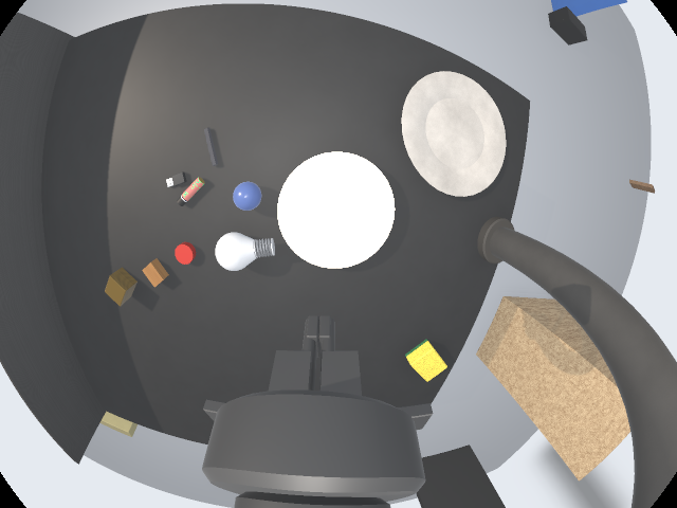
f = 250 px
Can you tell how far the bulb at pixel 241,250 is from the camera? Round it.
about 31 cm
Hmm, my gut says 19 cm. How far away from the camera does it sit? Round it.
about 31 cm
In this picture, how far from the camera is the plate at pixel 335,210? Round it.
about 36 cm
